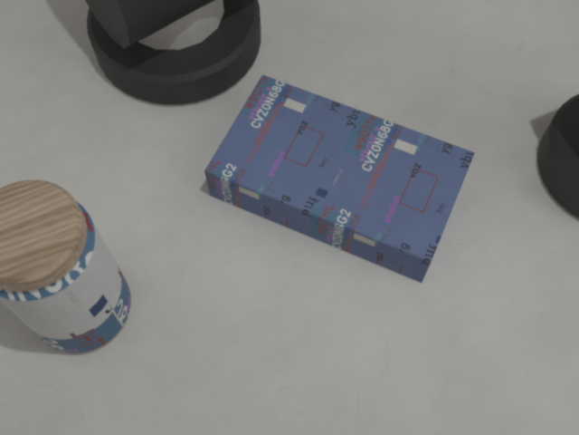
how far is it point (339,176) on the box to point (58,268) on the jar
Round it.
roughly 20 cm

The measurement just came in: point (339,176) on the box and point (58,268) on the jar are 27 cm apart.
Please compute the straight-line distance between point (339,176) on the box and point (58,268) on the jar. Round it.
It comes to 27 cm.

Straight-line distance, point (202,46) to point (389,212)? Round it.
26 cm

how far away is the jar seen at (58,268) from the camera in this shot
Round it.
It's 47 cm away.

